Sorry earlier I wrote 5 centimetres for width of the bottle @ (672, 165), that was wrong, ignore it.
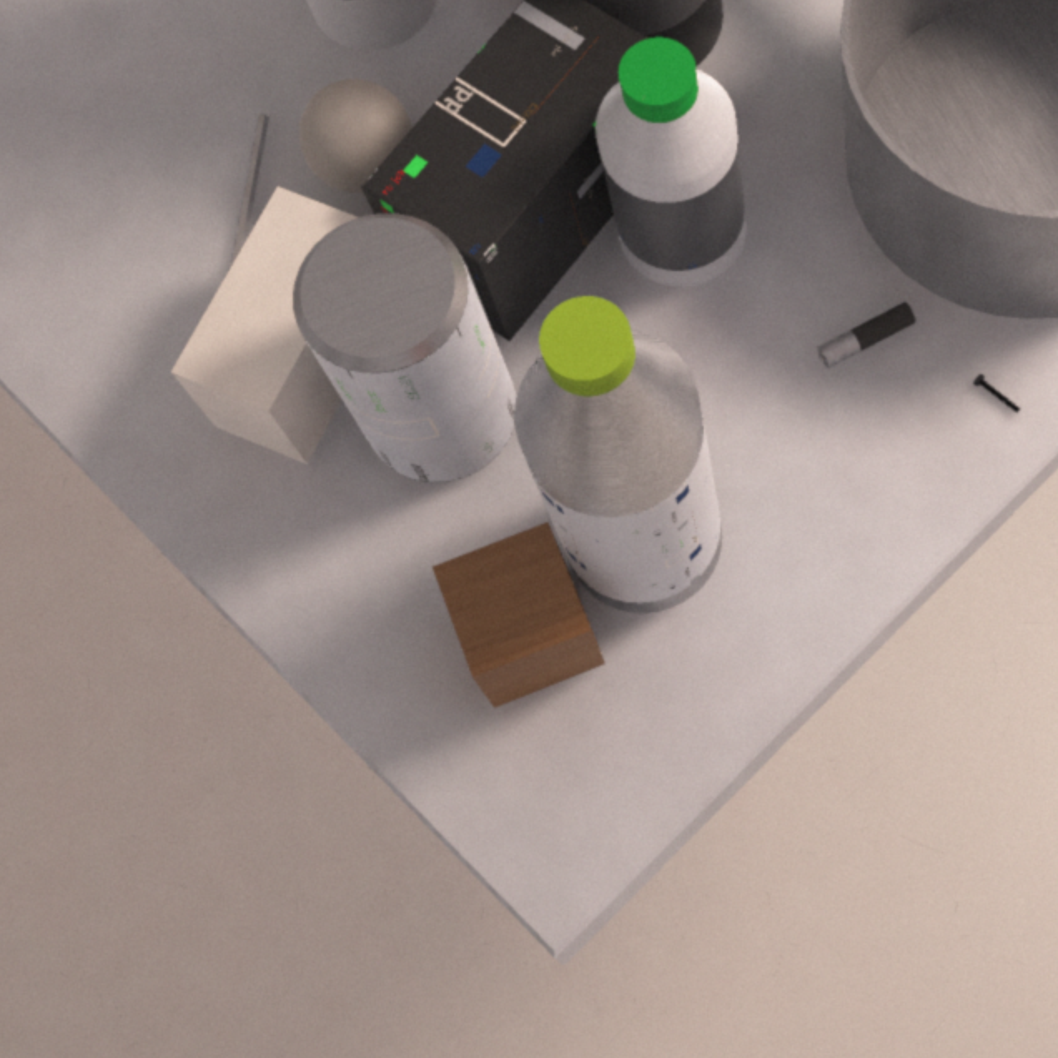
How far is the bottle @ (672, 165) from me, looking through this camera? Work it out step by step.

True size: about 5.5 cm
Opposite edges: (603, 169), (739, 154)
Size in pixels = sqrt((739 - 603)^2 + (169 - 154)^2) = 137 px
Focal length: about 1880 px
Distance from the camera = focal length * true size / size in pixels = 1880 * 5.5 / 137 = 75.5 cm
